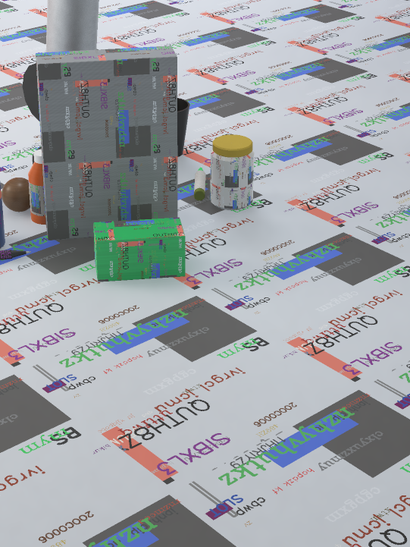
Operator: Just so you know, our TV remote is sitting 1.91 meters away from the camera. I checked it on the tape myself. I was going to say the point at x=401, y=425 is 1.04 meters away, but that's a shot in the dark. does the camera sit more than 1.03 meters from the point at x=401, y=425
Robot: yes
